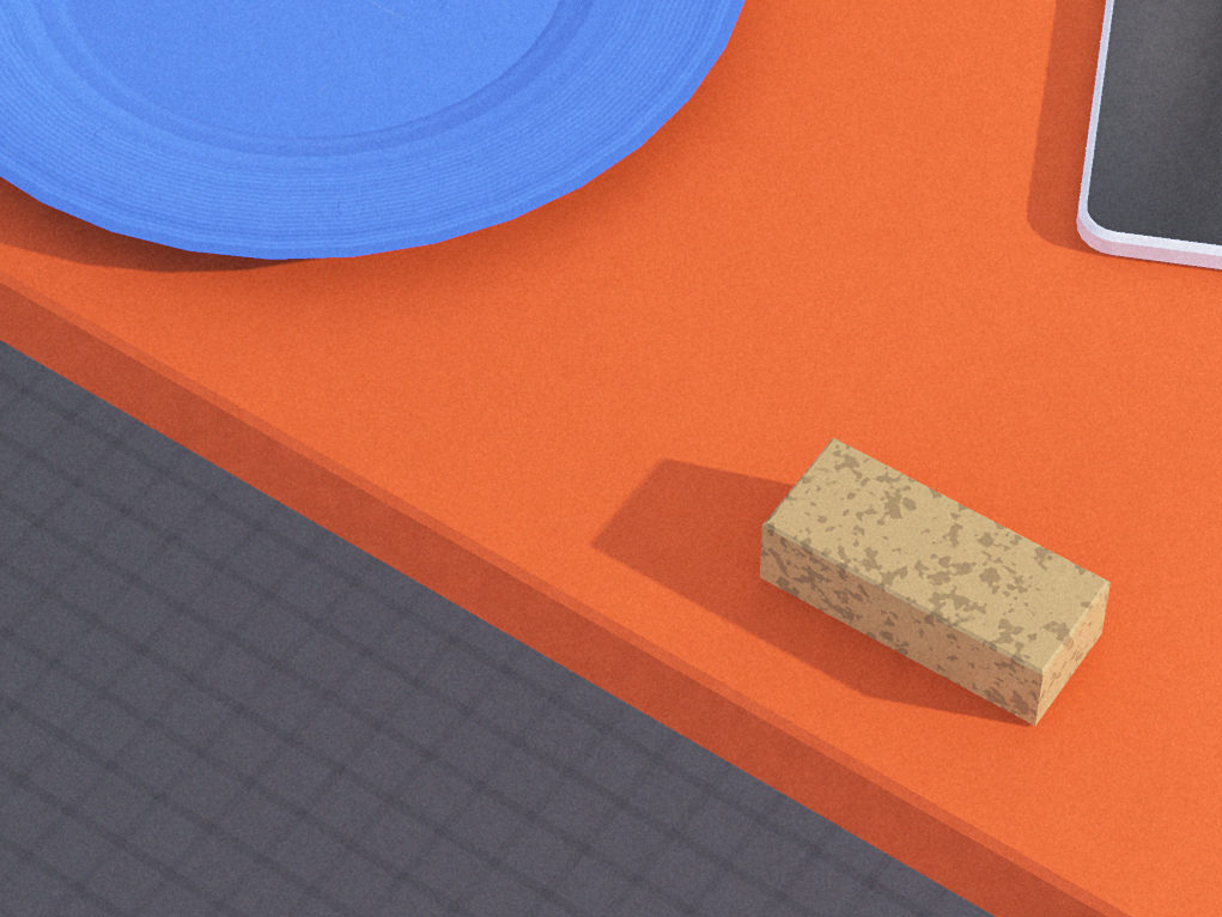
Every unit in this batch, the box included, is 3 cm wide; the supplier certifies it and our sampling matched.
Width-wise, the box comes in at 3 cm.
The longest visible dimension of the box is 6 cm.
